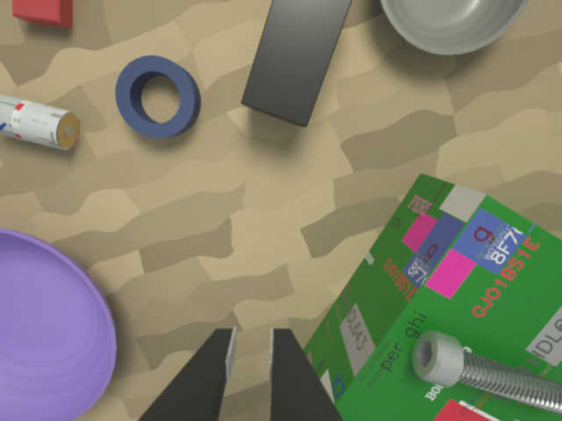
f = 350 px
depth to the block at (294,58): 0.188 metres.
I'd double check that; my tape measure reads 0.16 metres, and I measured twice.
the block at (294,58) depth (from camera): 0.16 metres.
